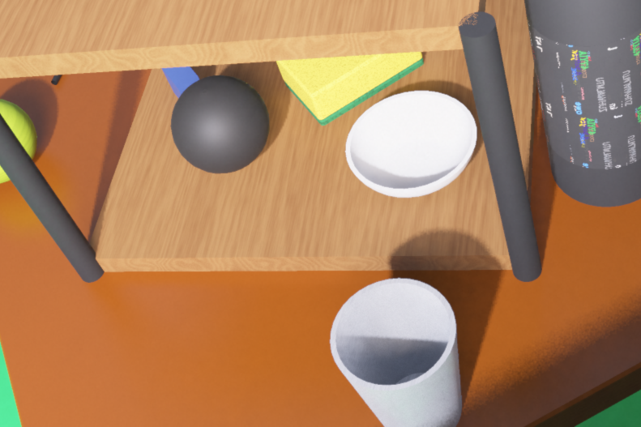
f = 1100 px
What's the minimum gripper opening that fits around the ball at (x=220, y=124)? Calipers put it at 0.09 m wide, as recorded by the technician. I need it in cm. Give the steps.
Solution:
Physical span ~ 9.0 cm (your figure)
So the width is 9.0 cm.
